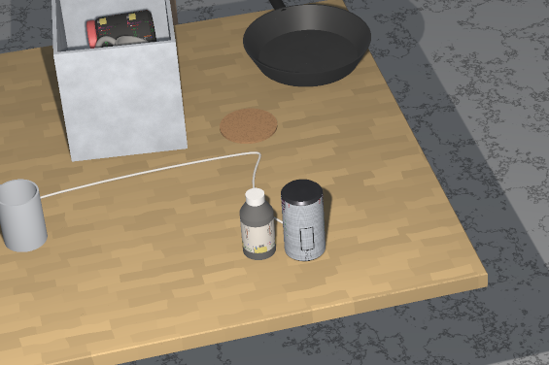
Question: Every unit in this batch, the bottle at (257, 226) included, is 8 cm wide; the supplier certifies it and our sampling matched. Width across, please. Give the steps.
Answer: Real span ≈ 8.0 cm (your figure)
Answer: 8.0 cm
